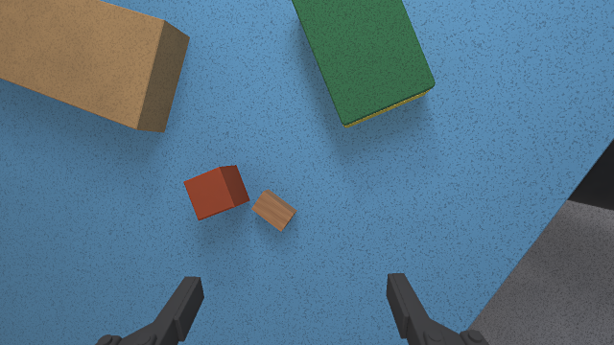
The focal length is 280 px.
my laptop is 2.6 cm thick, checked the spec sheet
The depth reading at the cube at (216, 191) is 22.8 cm.
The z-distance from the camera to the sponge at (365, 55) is 20.4 cm.
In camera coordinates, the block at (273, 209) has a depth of 24.3 cm.
